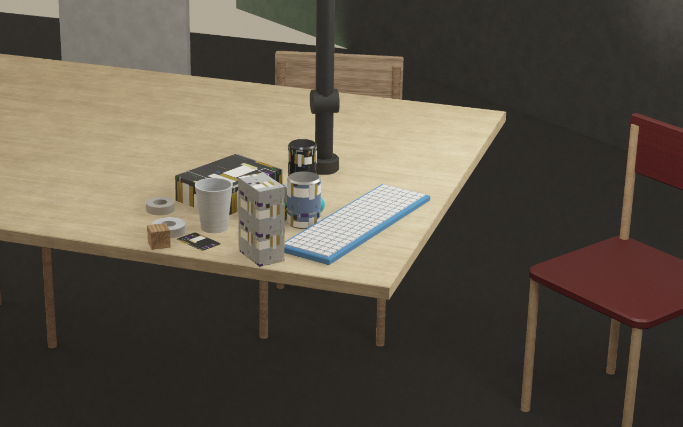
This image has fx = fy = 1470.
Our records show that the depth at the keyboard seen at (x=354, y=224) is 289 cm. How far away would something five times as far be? 1445 cm
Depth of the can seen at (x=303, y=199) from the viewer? Approximately 287 cm
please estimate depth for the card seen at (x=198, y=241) Approximately 283 cm
